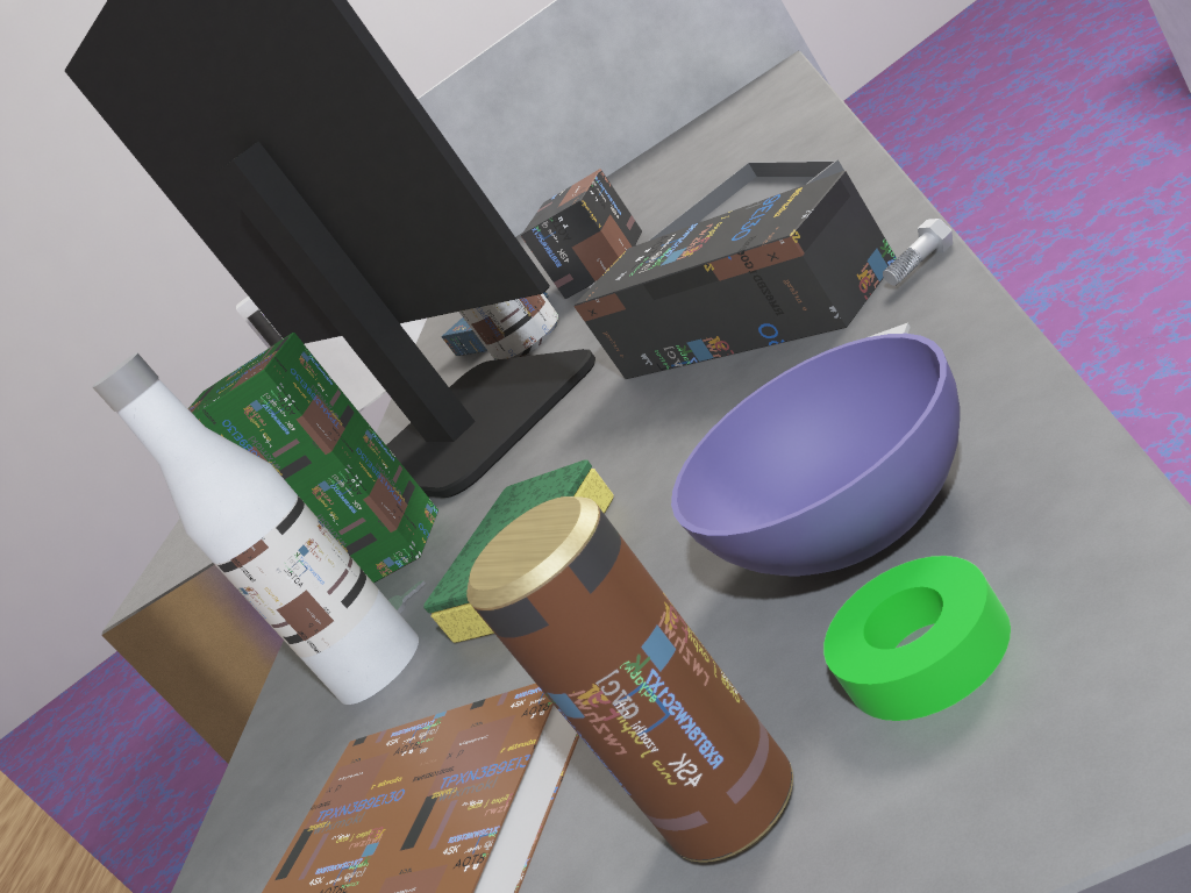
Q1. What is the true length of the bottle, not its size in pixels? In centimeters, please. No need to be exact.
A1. I'd put the bottle at 23 centimetres.

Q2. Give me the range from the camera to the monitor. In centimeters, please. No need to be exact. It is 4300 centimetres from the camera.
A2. That 4300 centimetres doesn't fit this picture. I'd estimate 91 centimetres.

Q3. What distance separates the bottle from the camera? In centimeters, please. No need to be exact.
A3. Estimated at 68 centimetres.

